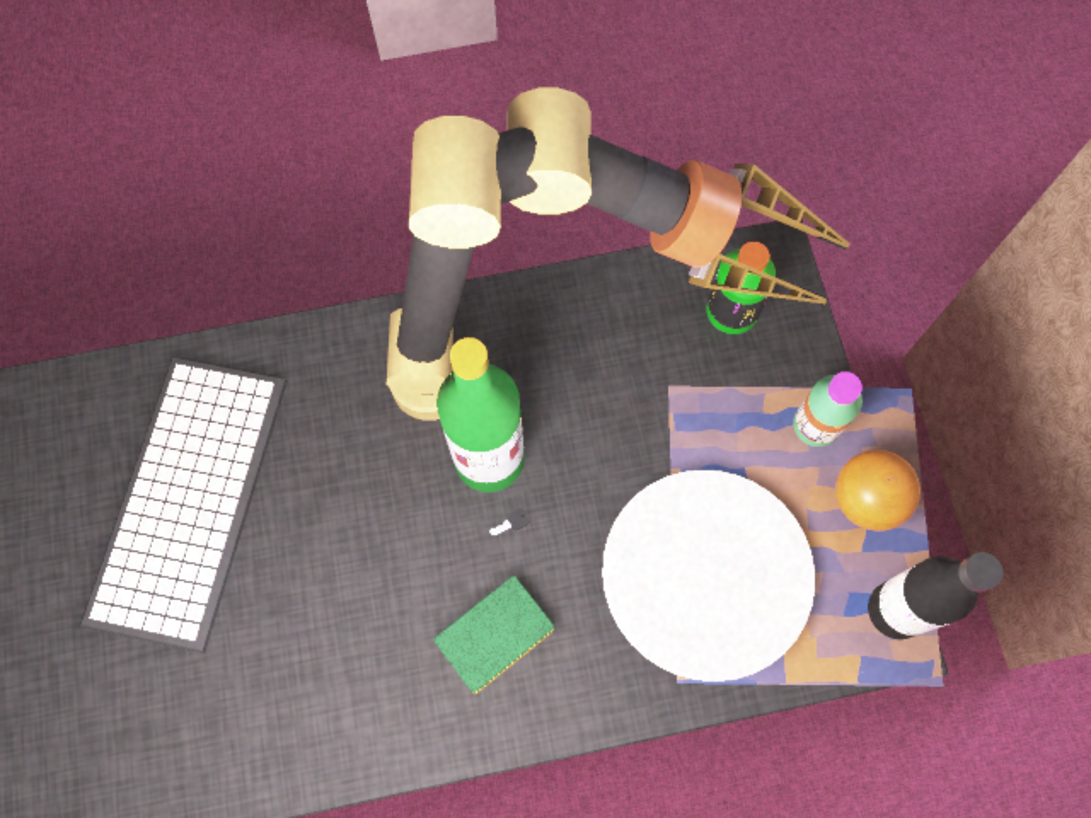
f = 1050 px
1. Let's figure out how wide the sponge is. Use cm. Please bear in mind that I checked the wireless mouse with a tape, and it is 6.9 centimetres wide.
6.9 centimetres.
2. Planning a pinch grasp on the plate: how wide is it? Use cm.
21.5 centimetres.
